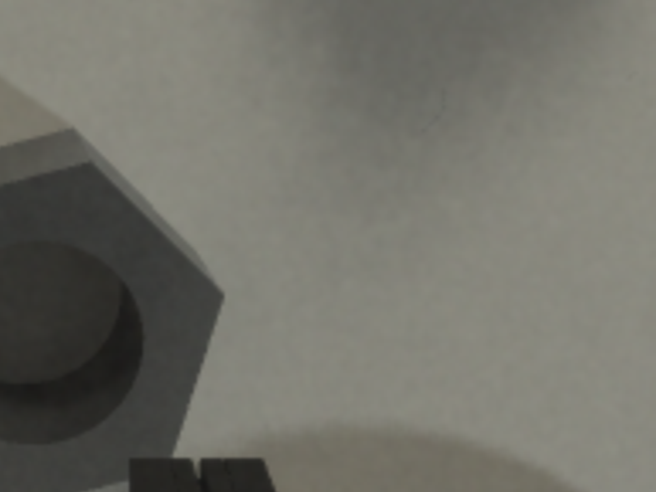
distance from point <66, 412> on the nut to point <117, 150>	3 cm
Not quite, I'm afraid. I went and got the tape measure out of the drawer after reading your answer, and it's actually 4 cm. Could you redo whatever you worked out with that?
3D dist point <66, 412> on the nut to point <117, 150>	4 cm
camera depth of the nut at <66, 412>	22 cm
